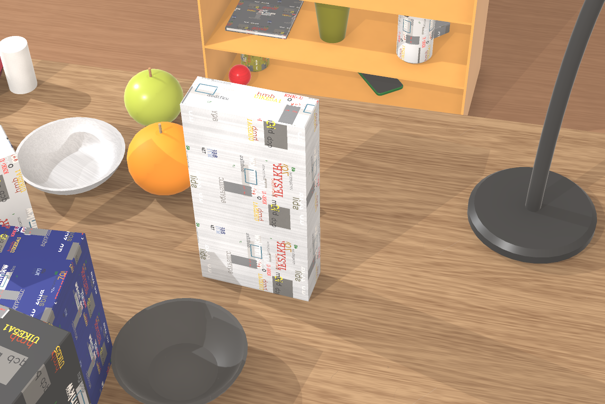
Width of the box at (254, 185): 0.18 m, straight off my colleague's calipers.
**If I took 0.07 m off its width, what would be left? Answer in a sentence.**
Going by the figure you gave, it's 0.11 m.

